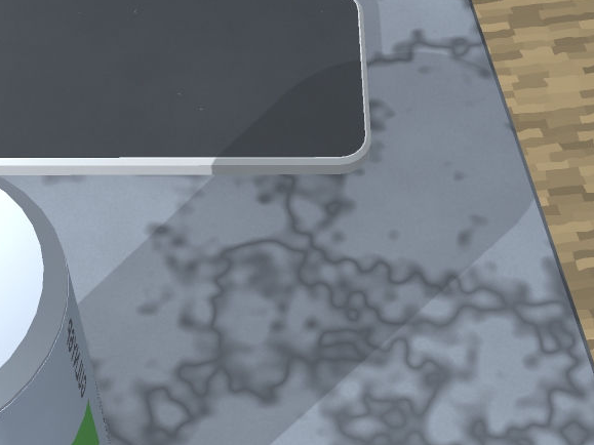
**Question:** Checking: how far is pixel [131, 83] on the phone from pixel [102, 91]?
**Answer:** 1 centimetre.

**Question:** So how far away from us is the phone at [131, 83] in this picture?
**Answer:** 41.2 centimetres.

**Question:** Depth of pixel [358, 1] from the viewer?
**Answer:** 44.6 centimetres.

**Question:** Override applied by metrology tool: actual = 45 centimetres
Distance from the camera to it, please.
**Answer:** 45 centimetres.

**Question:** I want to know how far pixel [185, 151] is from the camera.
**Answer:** 40 centimetres.

